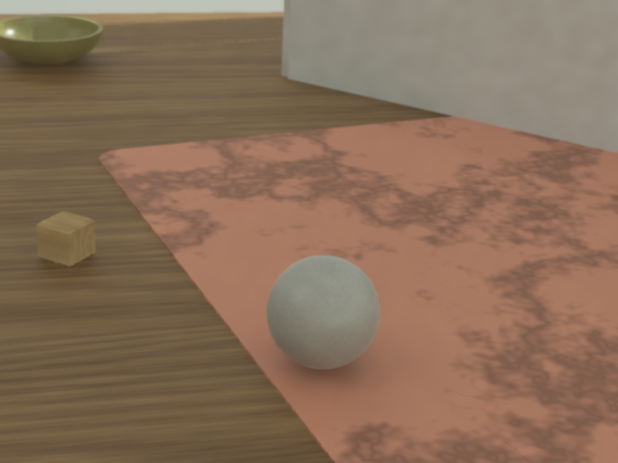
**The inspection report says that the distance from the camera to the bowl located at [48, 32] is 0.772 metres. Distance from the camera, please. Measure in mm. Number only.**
772

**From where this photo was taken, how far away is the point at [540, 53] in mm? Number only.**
626

